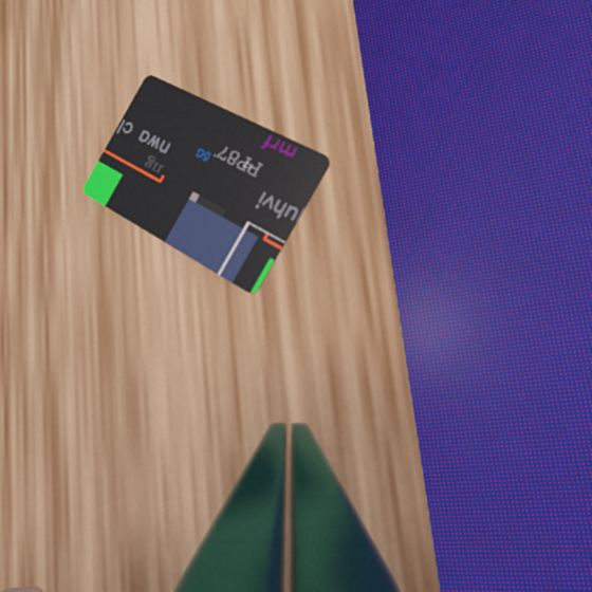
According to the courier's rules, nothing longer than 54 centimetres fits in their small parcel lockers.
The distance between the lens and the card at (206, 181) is 16 centimetres.
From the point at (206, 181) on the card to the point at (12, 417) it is 12 centimetres.
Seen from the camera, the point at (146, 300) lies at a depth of 16 centimetres.
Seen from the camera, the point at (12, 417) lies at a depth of 17 centimetres.
